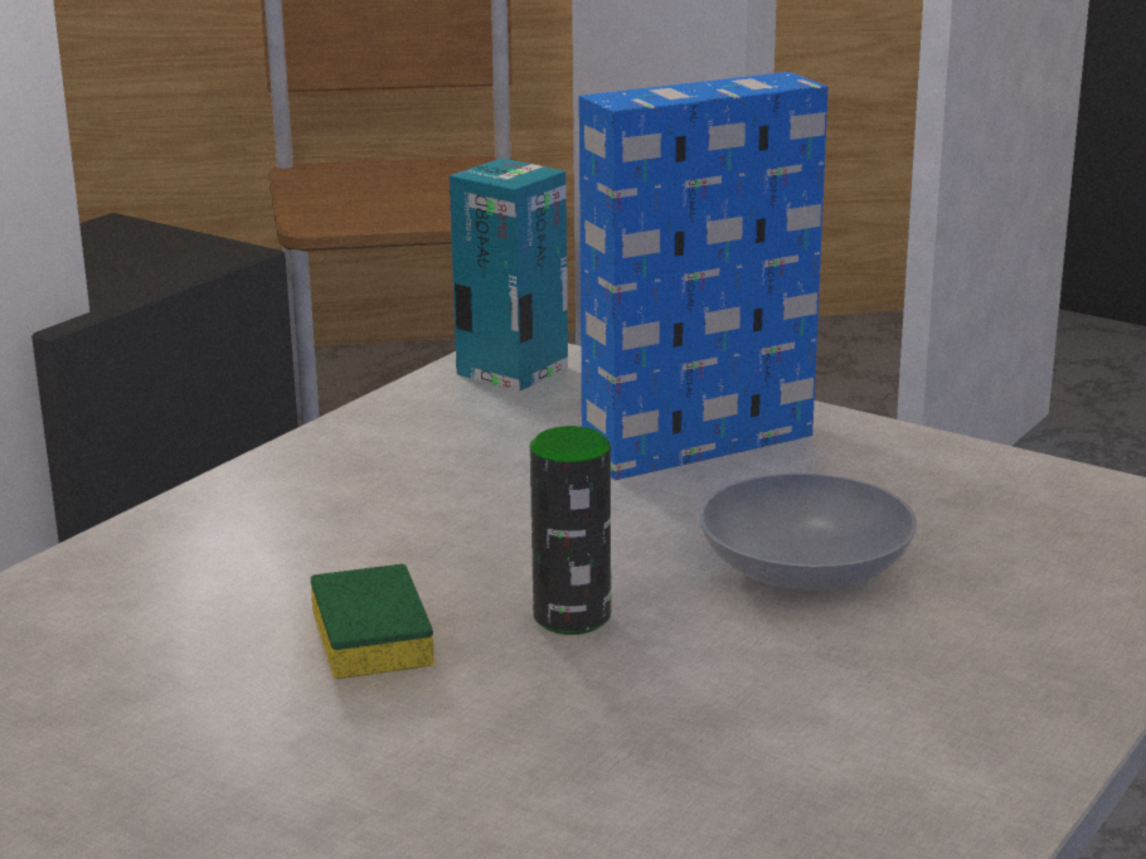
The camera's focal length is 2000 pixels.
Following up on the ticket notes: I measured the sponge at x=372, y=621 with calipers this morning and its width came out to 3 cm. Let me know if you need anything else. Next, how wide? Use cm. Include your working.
True span ≈ 3.0 cm (as stated)
Answer: 3.0 cm
